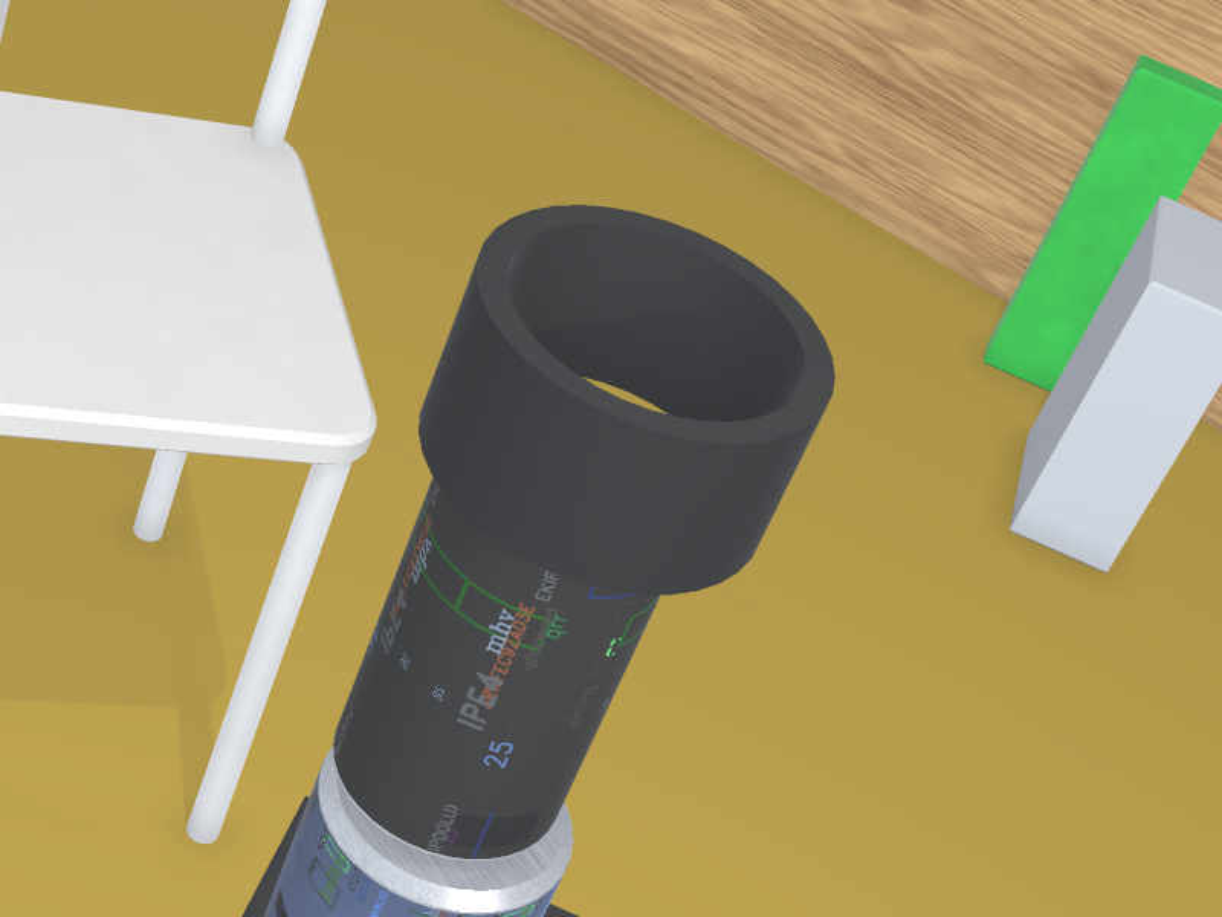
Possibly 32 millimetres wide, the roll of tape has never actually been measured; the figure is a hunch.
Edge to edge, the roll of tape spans 88 millimetres.
